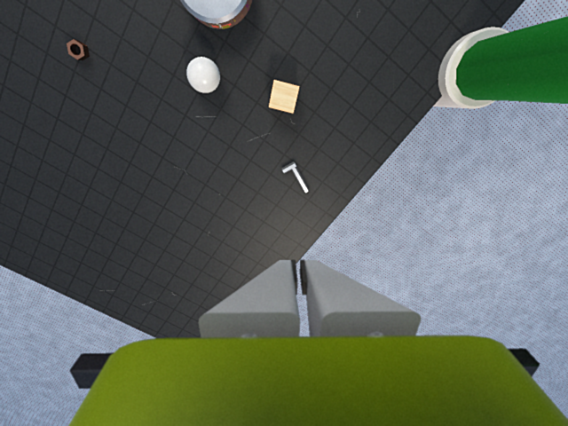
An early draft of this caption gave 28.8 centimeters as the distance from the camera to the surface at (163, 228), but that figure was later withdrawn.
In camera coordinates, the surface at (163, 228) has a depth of 44.2 centimeters.
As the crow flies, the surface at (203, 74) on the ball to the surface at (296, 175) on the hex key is 17.6 centimeters.
